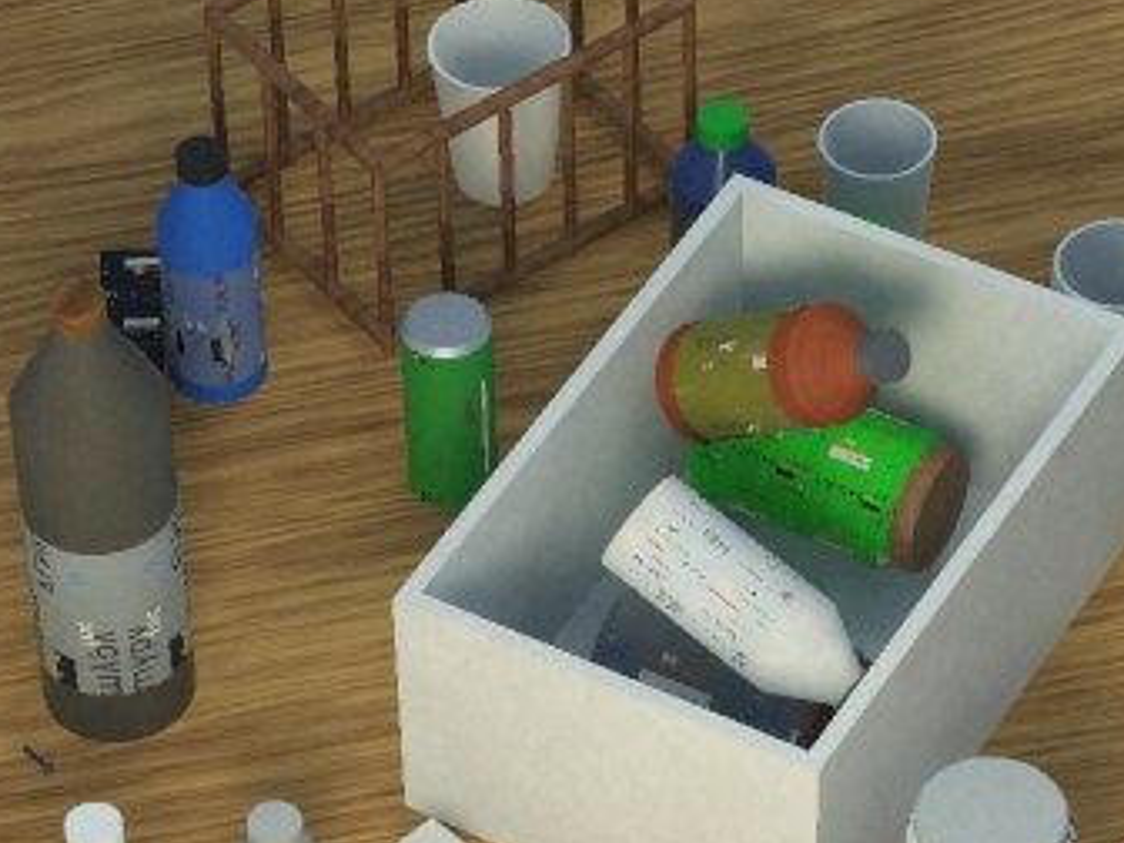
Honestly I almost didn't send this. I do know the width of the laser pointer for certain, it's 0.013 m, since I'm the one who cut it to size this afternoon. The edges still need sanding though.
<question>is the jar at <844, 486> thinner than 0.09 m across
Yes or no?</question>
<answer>yes</answer>
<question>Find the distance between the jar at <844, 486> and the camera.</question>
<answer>3.67 m</answer>
